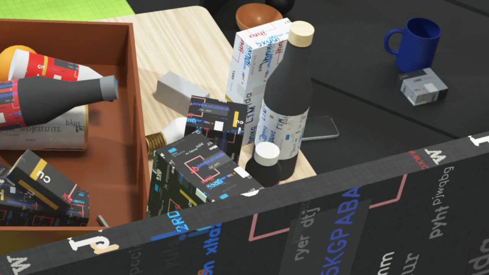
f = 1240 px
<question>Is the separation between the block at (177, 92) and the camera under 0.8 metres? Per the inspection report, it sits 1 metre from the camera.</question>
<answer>no</answer>
